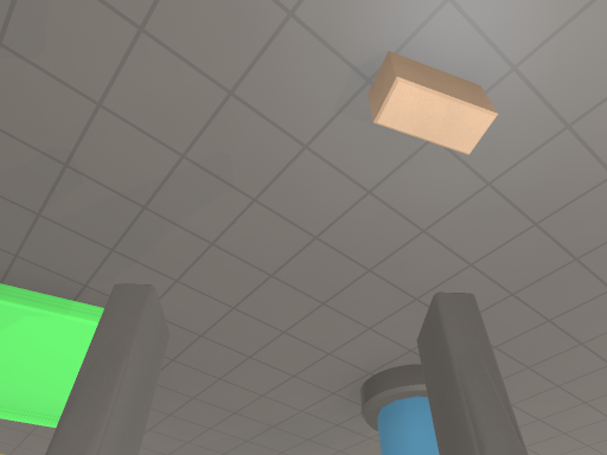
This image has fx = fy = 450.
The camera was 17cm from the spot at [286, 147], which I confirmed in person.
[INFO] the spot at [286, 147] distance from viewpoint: 17cm
